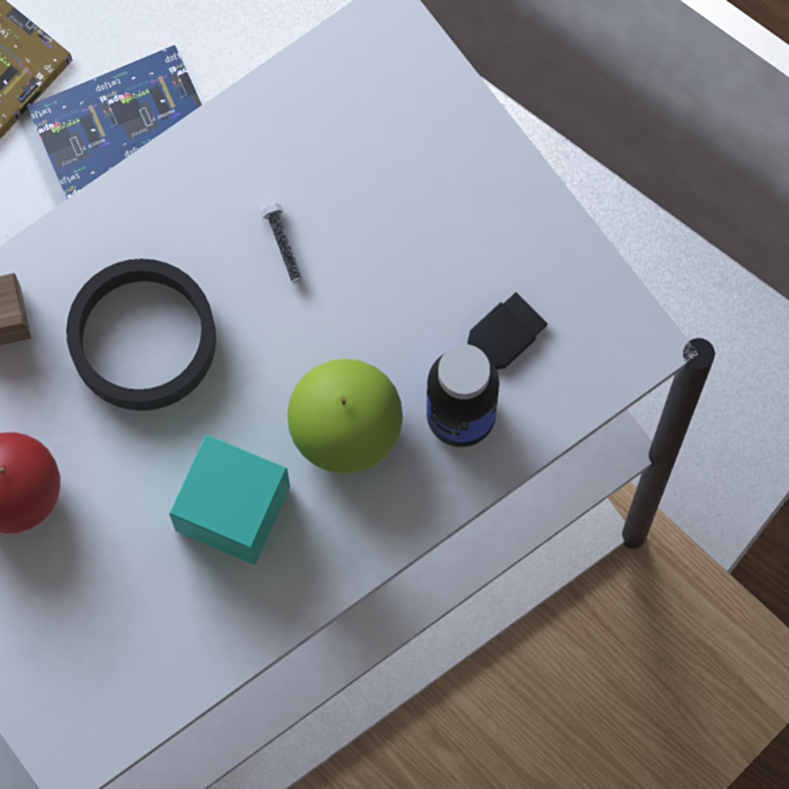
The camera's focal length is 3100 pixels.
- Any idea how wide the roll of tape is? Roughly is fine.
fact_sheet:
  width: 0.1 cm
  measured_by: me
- It looks closer to 0.1 meters, so I'd double-check that 0.1 cm.
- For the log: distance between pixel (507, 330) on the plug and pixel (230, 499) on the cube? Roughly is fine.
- Approx. 0.2 meters.
